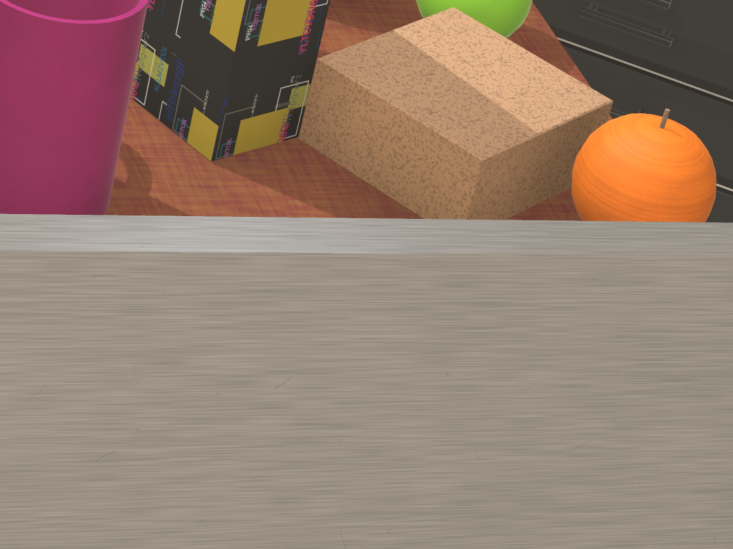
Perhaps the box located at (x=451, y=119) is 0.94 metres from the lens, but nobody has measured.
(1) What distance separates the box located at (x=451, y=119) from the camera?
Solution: 1.29 metres
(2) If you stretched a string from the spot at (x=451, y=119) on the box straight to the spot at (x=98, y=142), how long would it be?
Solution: 0.19 metres
